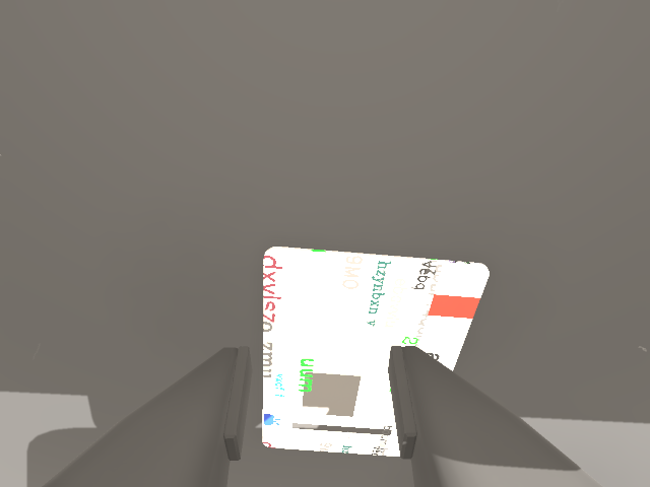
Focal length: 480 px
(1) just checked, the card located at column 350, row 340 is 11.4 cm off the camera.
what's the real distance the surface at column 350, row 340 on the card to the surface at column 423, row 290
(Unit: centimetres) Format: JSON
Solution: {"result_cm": 2.2}
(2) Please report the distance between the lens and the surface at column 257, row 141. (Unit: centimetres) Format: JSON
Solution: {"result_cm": 8.5}
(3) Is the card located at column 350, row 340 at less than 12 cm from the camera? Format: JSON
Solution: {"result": true}
